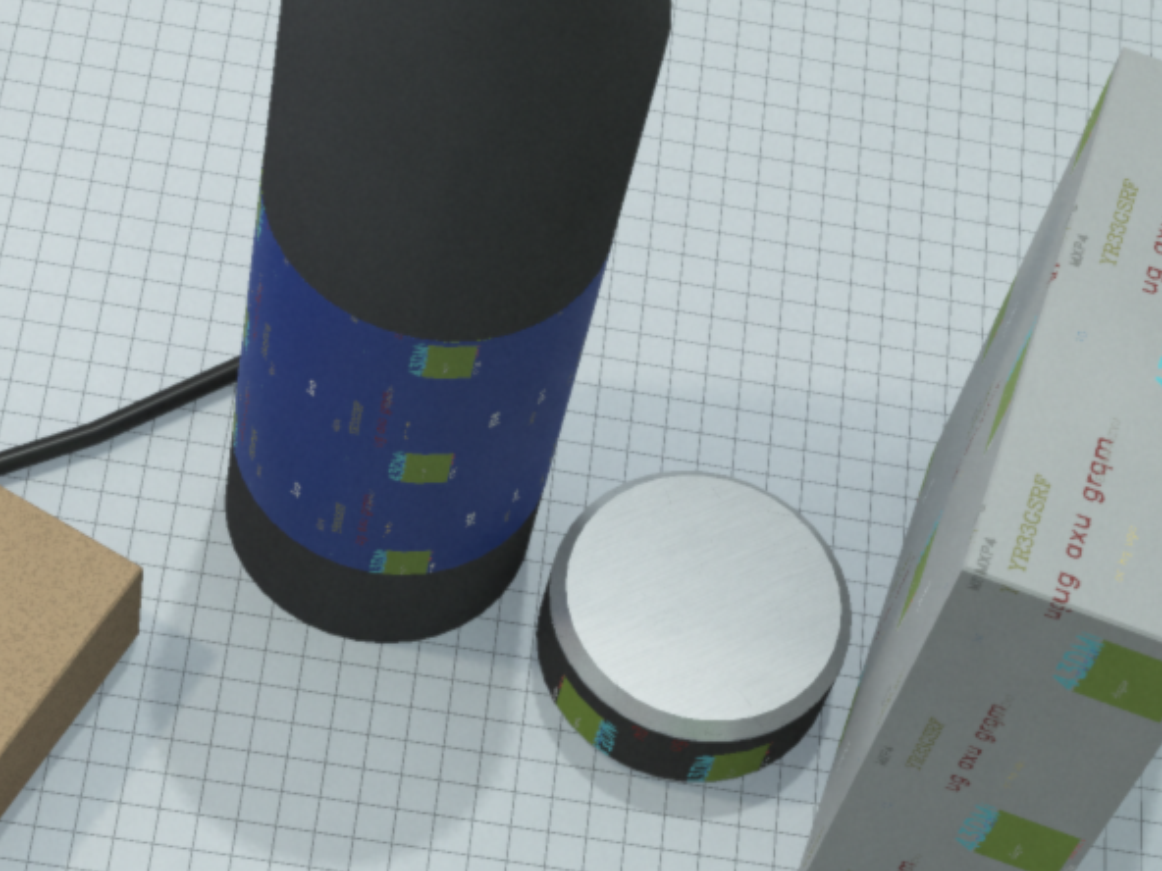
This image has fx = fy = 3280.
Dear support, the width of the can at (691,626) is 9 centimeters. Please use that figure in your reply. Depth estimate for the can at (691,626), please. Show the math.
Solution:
Physical size = 9.0 cm (your figure)
Endpoints: (557, 559), (827, 694)
Size in the image = sqrt((827 - 557)**2 + (694 - 559)**2) = 302 px
Distance = focal length * physical size / size in the image = 3280 * 9.0 / 302 = 97.7 cm
